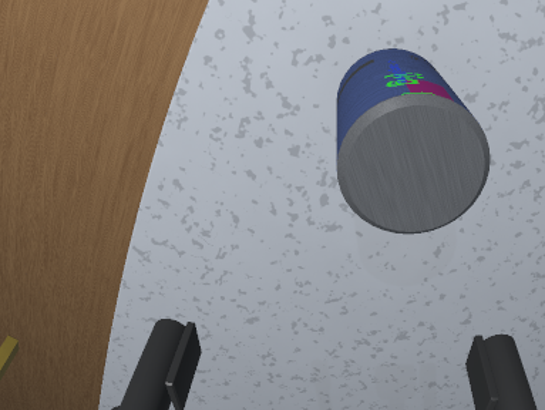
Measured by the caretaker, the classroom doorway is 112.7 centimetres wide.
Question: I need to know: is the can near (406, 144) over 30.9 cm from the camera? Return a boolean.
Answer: False

